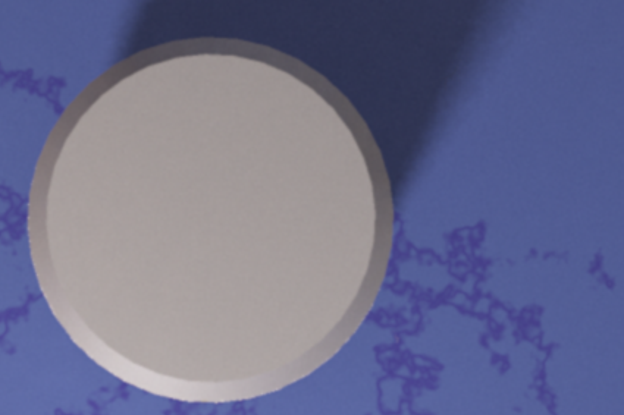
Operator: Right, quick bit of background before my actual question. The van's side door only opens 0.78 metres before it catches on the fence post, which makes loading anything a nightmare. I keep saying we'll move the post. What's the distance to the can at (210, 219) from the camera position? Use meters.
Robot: ~0.452 metres
